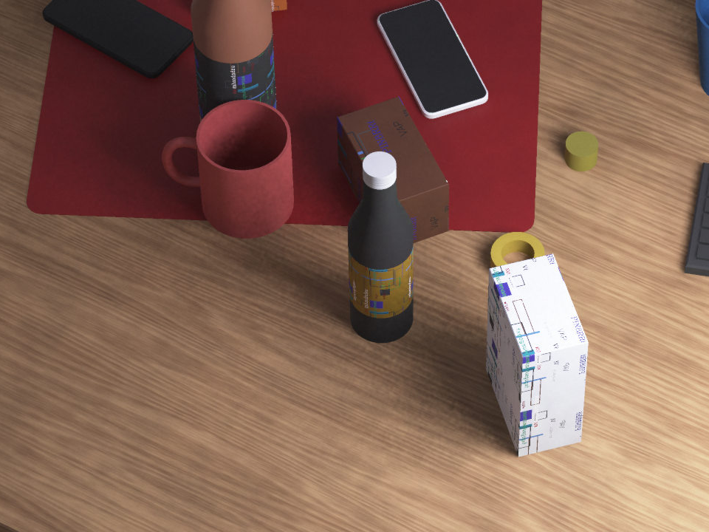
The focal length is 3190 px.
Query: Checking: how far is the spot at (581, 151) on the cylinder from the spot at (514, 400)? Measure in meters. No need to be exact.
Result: 0.3 metres
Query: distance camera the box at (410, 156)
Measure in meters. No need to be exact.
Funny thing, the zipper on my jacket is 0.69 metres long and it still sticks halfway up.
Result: 3 metres
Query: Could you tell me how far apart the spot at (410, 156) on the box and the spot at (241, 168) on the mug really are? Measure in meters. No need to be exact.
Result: 0.2 metres
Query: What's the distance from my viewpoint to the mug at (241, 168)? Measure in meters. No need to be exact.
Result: 3.1 metres
